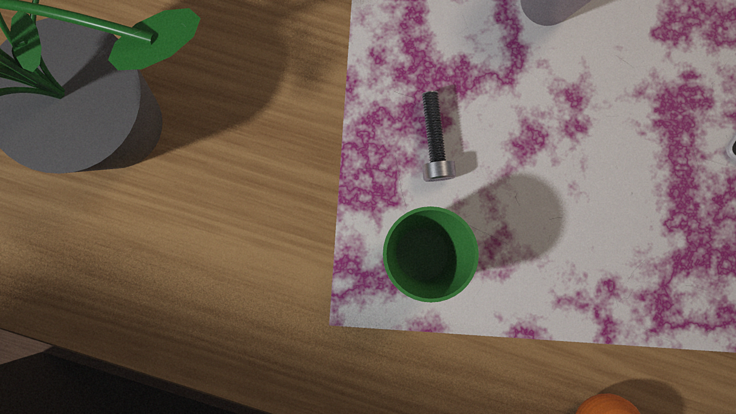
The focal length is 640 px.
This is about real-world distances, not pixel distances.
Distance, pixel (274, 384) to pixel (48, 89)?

12 inches

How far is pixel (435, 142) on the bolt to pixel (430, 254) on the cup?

4 inches

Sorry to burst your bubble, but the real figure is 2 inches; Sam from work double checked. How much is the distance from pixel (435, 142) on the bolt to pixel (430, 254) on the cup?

2 inches

